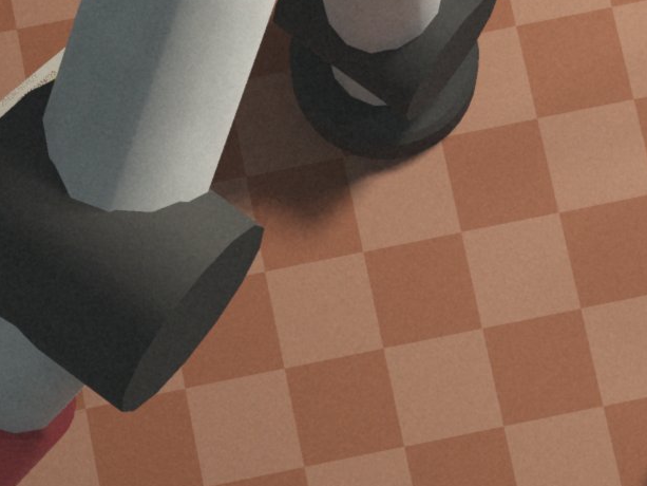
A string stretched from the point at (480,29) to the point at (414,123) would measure 7.2 centimetres.
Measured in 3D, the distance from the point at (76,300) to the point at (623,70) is 60.5 centimetres.
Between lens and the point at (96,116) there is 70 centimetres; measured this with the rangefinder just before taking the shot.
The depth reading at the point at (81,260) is 70.6 centimetres.
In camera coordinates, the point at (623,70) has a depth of 121.5 centimetres.
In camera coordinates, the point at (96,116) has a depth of 70 centimetres.
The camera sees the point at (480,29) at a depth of 113.5 centimetres.
